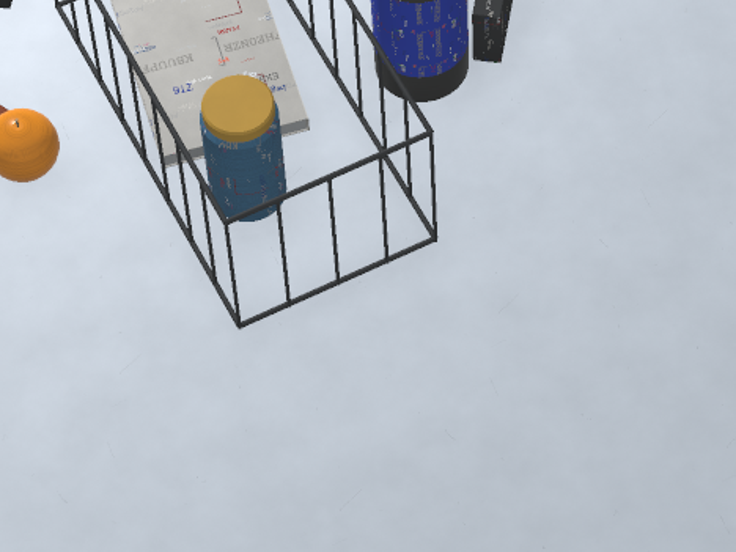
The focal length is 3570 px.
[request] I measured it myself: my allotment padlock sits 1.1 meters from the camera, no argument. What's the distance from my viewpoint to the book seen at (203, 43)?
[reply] 3.32 meters
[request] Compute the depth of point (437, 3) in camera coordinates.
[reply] 3.18 meters
